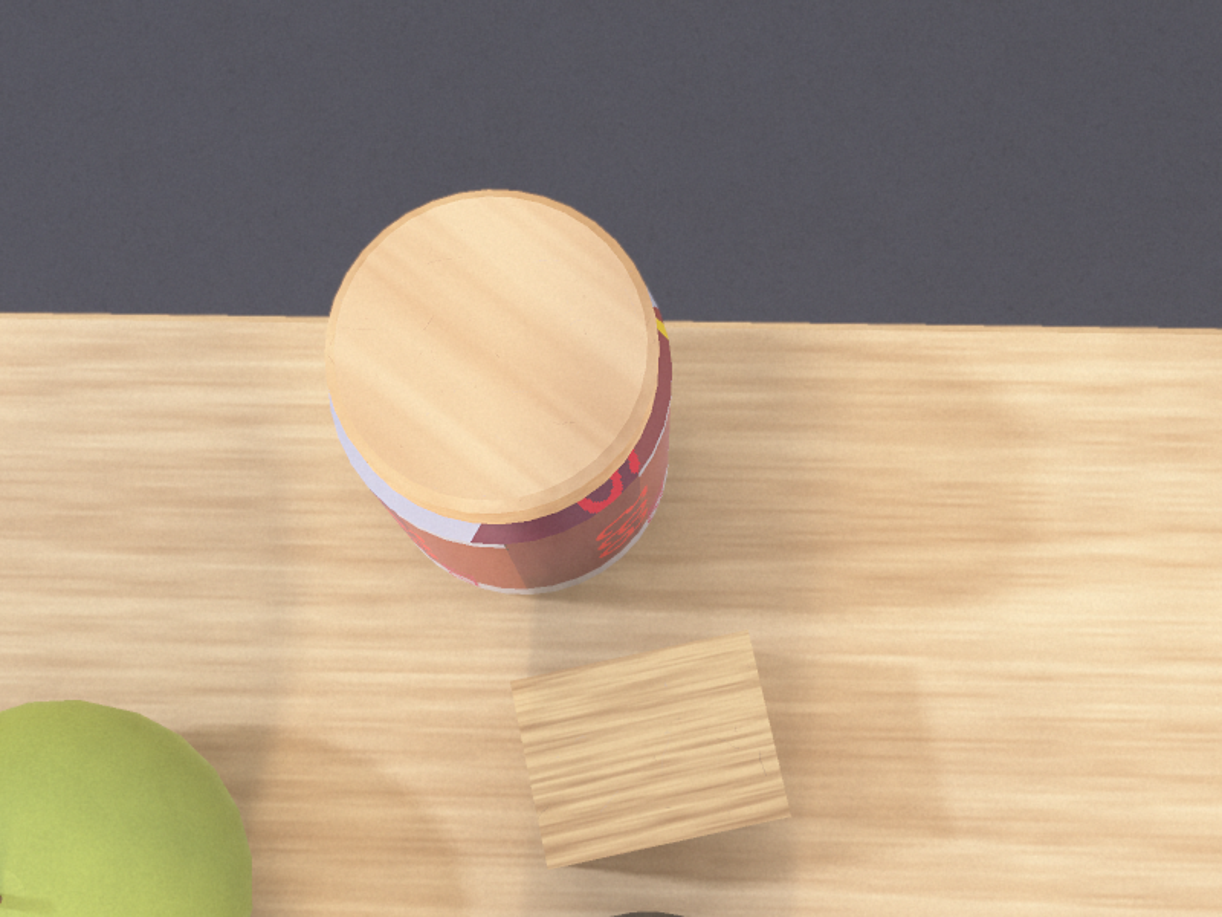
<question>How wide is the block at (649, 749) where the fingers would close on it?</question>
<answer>about 48 mm</answer>
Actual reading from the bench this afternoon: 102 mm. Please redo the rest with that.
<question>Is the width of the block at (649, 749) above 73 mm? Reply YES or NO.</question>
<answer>YES</answer>
